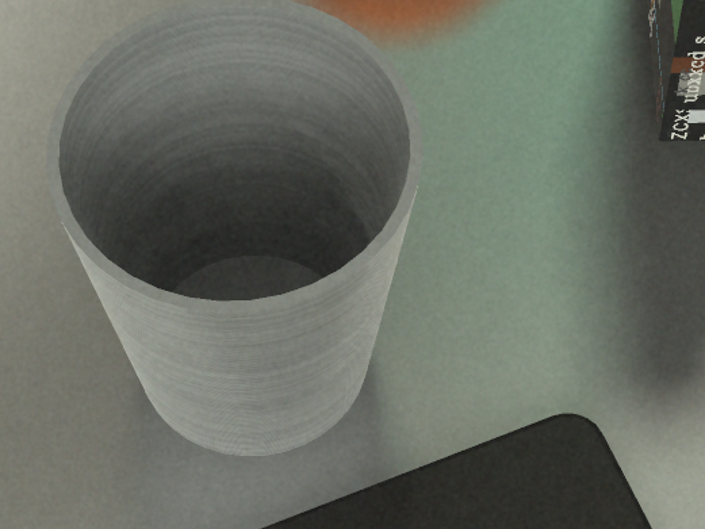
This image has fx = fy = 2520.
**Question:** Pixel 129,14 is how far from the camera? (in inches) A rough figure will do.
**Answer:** 29 inches or so.

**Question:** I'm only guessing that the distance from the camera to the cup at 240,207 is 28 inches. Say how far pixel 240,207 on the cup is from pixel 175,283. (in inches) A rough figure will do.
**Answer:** approx 1 inch

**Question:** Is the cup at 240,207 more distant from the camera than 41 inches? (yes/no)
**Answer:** No

